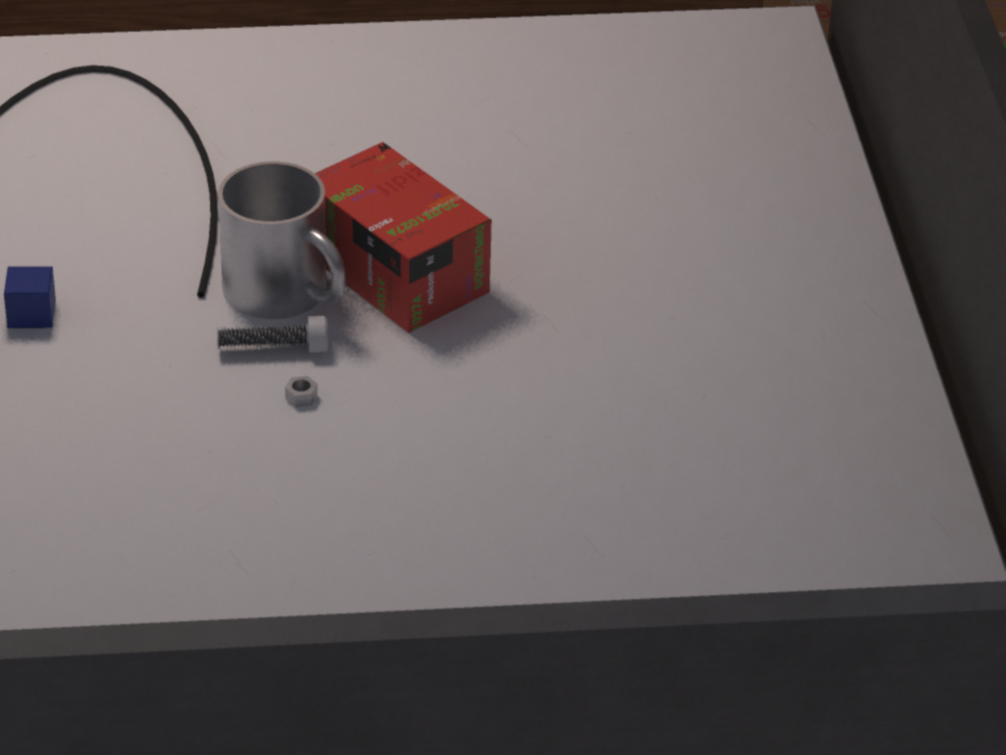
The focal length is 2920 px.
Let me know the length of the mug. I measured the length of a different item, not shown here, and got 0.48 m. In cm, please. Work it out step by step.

Depth ~ 203.4 cm
Edge pixels: (274, 162), (286, 317)
Size in pixels = sqrt((286 - 274)**2 + (317 - 162)**2) = 155 px
Actual size = depth * size in pixels / focal length = 203.4 * 155 / 2920 = 10.8 cm
